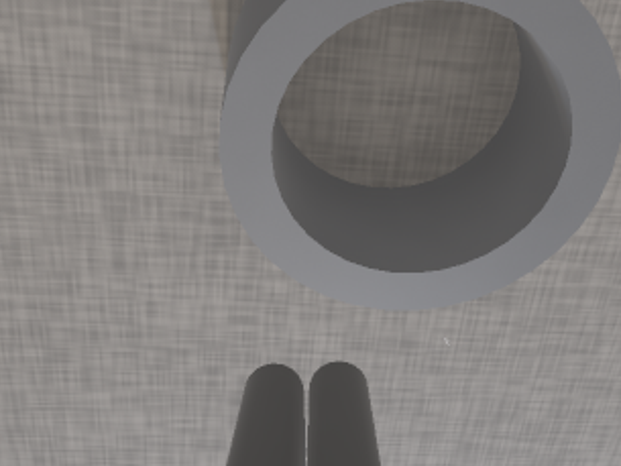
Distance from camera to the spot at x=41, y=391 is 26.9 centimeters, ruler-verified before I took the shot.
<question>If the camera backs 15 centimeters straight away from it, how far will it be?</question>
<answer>41.9 centimeters</answer>
